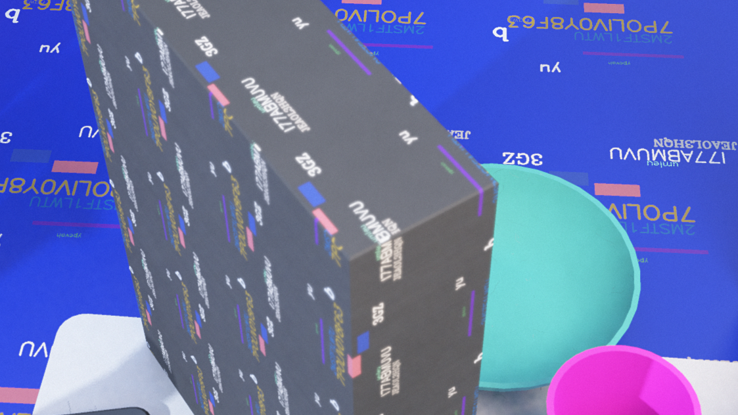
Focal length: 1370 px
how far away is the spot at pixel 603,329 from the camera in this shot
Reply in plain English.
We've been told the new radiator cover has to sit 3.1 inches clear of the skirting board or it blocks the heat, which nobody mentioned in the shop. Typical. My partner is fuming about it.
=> About 27.4 inches from the camera.
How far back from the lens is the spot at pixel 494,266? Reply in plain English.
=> Roughly 29.2 inches.
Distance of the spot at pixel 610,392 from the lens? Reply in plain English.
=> Somewhere near 24.4 inches.
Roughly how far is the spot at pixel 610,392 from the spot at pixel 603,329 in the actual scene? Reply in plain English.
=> Estimated: 3.1 inches.
